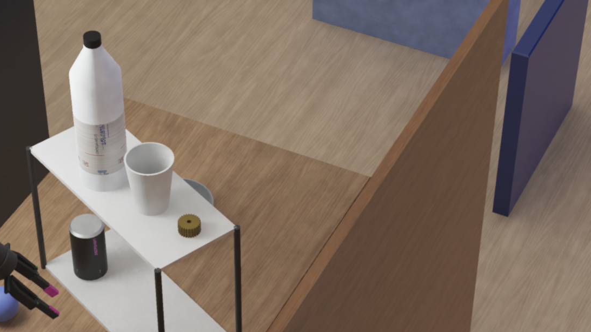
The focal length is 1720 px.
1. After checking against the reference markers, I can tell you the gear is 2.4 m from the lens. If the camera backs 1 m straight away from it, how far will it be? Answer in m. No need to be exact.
That would be 3.4 m.
